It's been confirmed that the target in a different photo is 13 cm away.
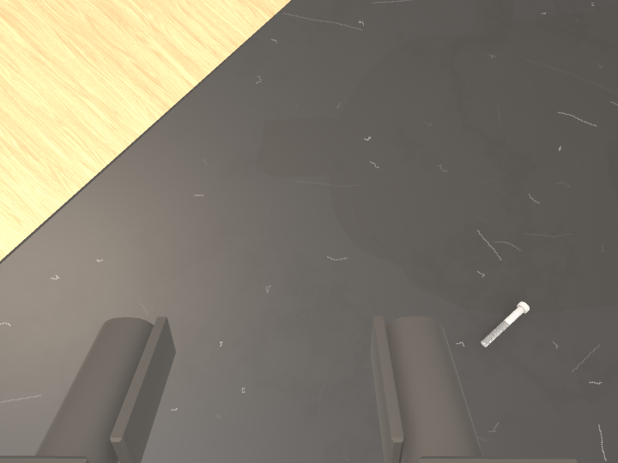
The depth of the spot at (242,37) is 93.5 cm.
